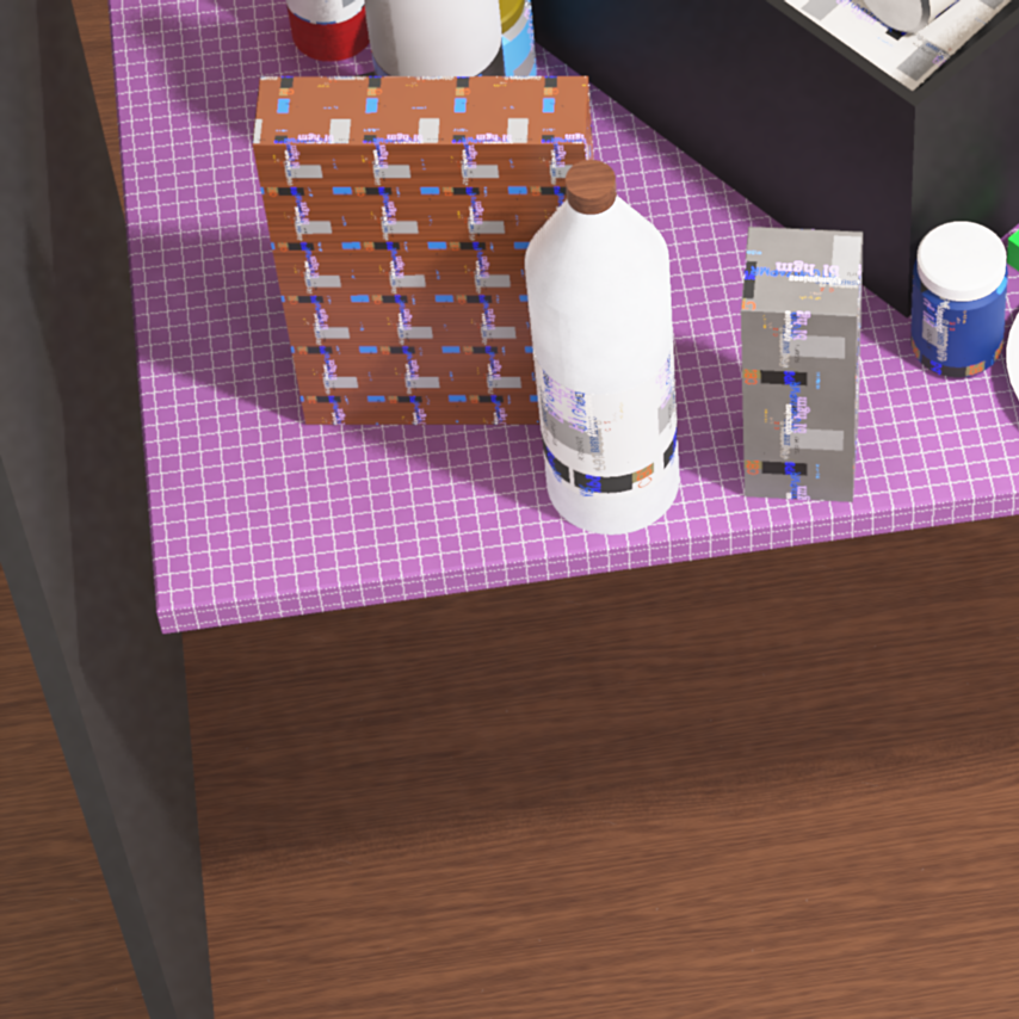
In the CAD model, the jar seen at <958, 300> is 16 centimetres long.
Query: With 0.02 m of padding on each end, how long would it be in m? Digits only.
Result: 0.2
